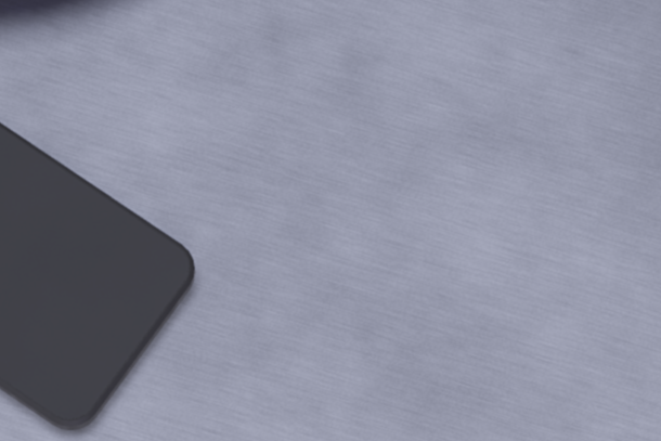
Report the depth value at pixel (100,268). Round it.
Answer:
Close to 1.4 m.
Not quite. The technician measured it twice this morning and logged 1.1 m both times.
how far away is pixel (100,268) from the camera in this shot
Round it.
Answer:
1.1 m from the camera.
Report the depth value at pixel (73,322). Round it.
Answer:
That's 1.1 m.
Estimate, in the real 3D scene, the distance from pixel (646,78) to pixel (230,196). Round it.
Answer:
Straight line: 0.1 m.
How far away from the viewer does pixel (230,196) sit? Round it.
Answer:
1.1 m from the camera.
